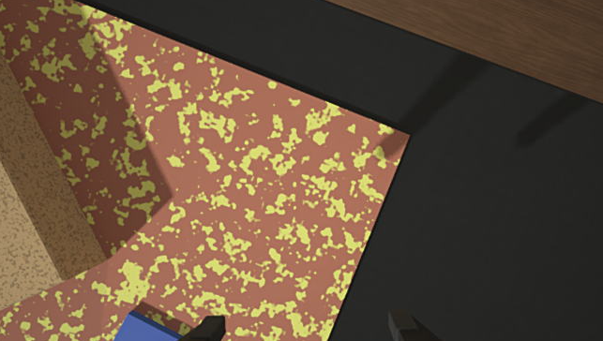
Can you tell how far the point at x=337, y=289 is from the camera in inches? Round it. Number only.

7

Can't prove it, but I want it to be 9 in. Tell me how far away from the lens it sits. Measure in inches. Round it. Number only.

7

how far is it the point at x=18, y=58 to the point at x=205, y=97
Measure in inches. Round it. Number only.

4

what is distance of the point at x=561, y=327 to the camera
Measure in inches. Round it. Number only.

7

